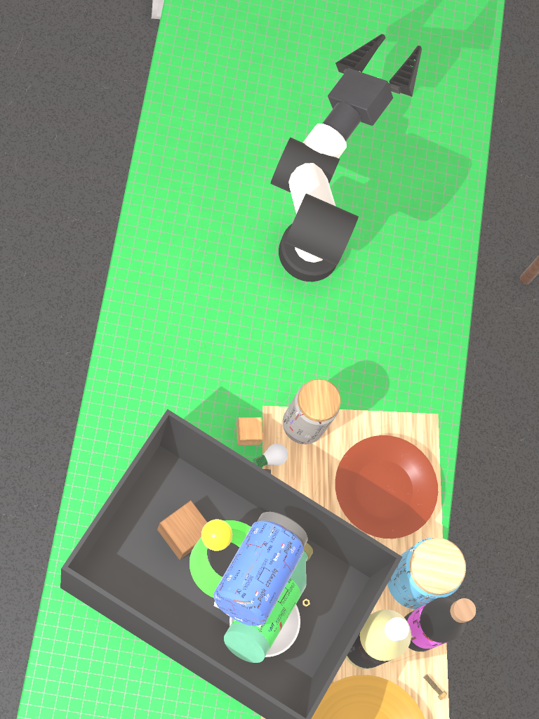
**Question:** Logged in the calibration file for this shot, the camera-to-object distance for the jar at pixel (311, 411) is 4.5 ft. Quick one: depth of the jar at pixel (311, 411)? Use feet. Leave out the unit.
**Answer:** 4.5

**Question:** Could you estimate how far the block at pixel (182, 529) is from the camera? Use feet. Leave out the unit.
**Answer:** 4.5

